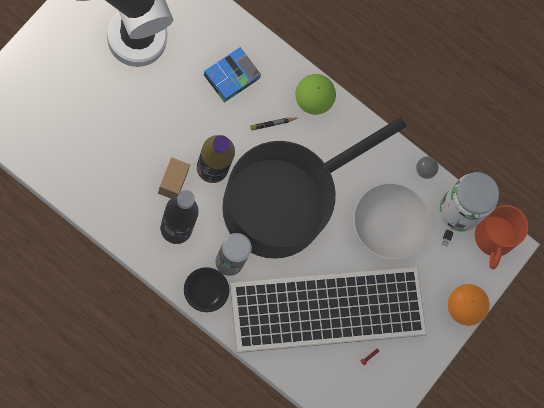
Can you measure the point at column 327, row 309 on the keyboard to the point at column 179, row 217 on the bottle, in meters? 0.35 m.
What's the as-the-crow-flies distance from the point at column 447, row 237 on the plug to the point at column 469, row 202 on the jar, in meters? 0.14 m.
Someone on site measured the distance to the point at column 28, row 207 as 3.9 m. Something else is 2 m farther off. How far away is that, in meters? 5.9 m.
